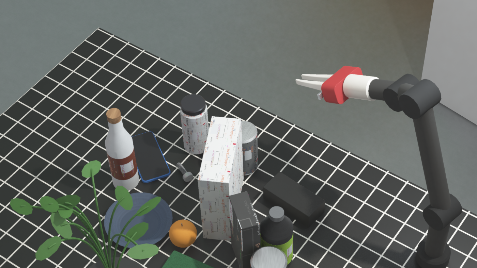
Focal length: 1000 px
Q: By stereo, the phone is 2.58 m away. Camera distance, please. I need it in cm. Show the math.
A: Depth = 258.0 cm (as stated)
So the depth is 258.0 cm.
